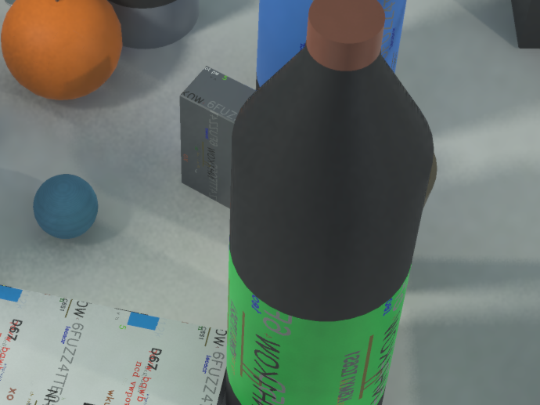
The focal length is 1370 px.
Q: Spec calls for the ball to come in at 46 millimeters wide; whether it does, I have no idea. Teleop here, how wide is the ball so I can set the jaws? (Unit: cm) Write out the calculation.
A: Distance ≈ 82.6 cm
Edge pixels: (33, 206), (97, 206)
Size in the image = 97 - 33 = 64 px
True size = distance * size in the image / focal length = 82.6 * 64 / 1370 = 3.9 cm
